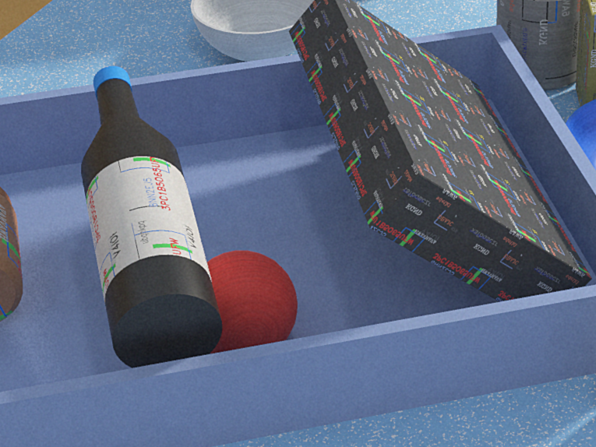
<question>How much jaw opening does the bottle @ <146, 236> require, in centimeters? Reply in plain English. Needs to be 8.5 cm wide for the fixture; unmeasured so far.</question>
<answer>Width-wise, the bottle @ <146, 236> comes in at 7.4 centimetres.</answer>
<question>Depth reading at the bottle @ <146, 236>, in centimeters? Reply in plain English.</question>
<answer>The distance between the lens and the bottle @ <146, 236> is 105.8 centimetres.</answer>
